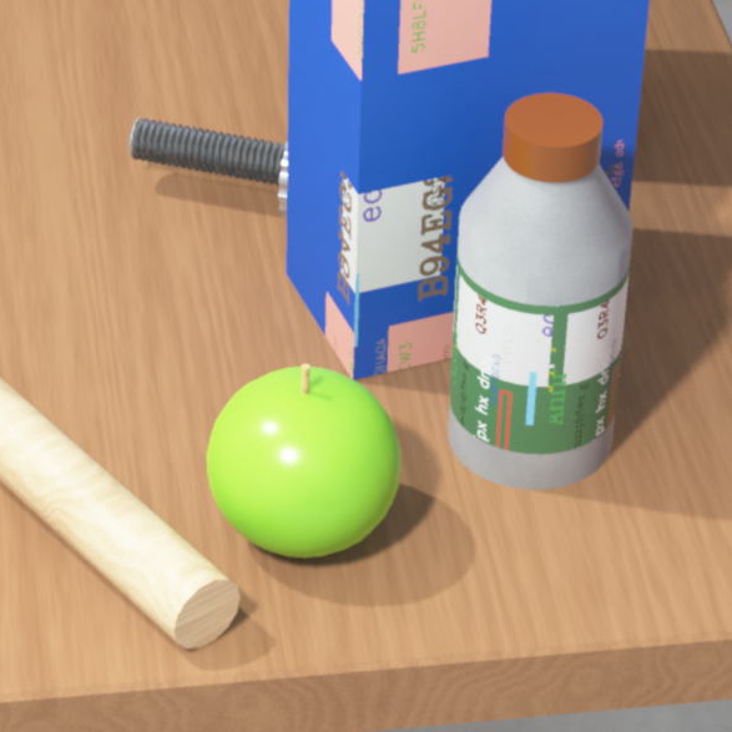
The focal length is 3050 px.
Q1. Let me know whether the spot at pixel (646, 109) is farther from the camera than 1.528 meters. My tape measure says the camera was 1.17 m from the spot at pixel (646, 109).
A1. no

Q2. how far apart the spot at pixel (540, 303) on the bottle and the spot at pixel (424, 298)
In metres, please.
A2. roughly 0.086 meters

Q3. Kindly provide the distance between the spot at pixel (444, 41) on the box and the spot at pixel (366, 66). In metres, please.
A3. roughly 0.027 meters

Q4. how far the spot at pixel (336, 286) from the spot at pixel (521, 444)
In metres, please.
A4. roughly 0.093 meters

